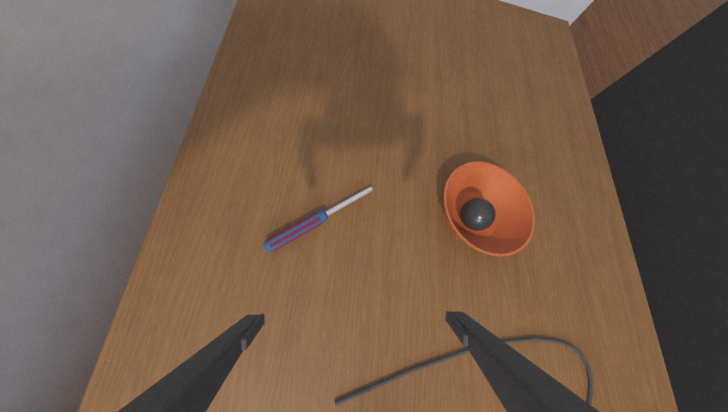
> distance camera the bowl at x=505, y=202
38.1 centimetres
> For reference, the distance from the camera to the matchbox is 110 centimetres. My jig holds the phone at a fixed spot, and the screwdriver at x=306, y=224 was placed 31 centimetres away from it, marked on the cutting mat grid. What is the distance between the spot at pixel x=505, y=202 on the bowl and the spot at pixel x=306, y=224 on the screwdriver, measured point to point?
27.5 centimetres
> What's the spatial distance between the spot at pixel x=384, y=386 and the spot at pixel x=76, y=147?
40.4 centimetres
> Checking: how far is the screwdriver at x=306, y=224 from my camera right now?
31 centimetres
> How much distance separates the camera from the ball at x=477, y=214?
32.8 centimetres
